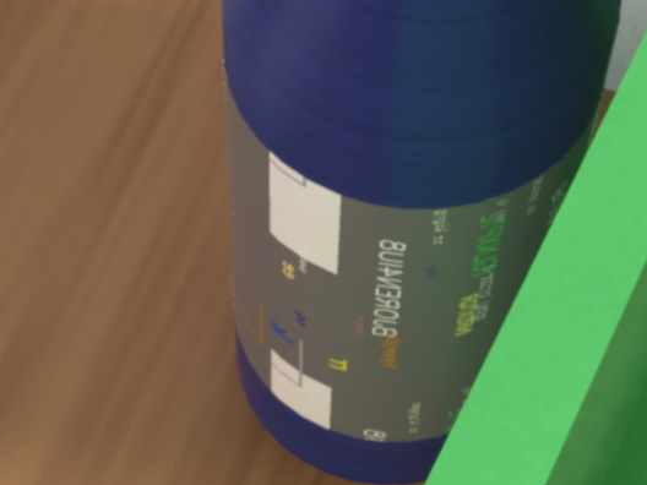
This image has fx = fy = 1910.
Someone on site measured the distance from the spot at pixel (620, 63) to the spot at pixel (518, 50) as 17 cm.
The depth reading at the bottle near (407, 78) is 26.9 cm.
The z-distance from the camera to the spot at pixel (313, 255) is 31 cm.
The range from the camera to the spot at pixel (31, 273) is 40.1 cm.
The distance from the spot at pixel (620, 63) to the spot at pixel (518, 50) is 17 cm.
